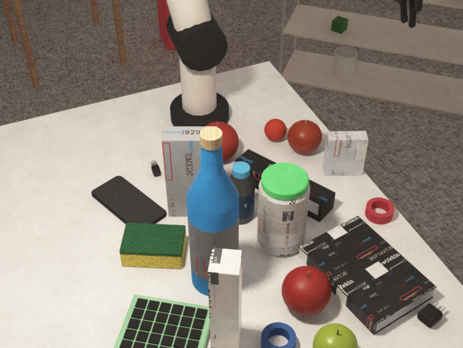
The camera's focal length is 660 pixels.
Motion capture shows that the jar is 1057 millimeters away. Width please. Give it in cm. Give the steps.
Distance = 105.7 cm, as given
Edge pixels: (258, 208), (307, 210)
Apparent span = sqrt((307 - 258)^2 + (210 - 208)^2) = 49 px
Actual span = distance * apparent span / focal length = 105.7 * 49 / 660 = 7.8 cm
